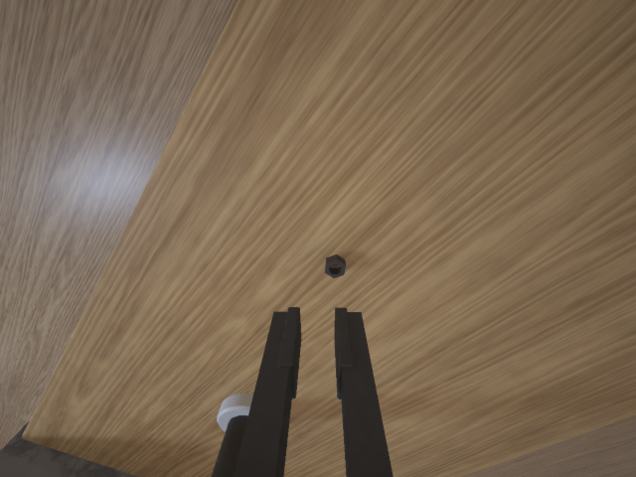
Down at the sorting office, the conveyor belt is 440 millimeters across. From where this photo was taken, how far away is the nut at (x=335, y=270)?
Maybe 244 millimeters.
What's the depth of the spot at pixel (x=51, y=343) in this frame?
I'd say 1245 millimeters.
